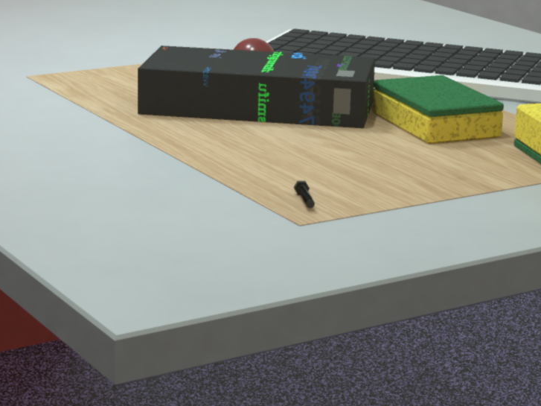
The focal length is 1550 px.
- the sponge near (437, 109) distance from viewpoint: 1176 millimeters
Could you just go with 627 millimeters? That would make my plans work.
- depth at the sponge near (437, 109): 1176 millimeters
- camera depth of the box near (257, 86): 1223 millimeters
